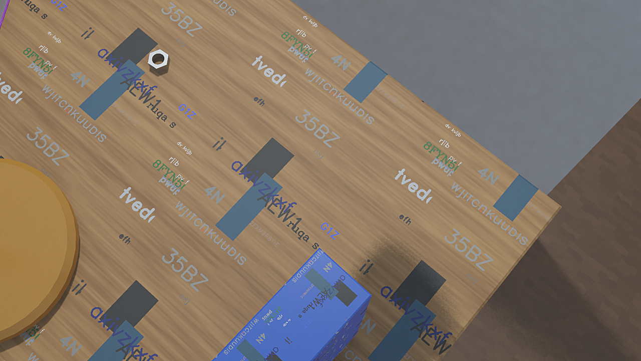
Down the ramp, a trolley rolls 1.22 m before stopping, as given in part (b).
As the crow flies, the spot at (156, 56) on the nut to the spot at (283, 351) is 0.33 m.
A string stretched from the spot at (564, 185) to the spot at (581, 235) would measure 0.11 m.
